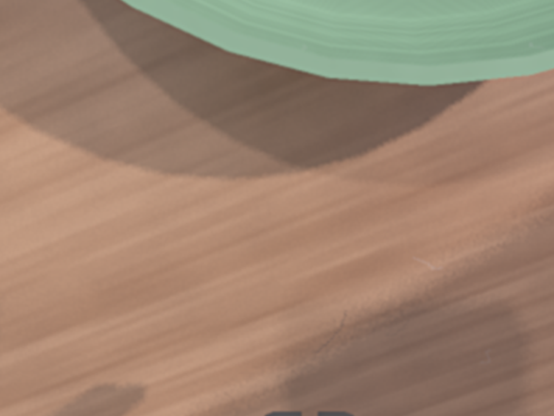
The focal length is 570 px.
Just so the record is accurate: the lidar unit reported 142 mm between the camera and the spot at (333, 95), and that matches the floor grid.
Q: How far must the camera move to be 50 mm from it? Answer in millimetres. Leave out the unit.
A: 92
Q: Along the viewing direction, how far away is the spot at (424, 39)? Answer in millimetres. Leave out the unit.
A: 102
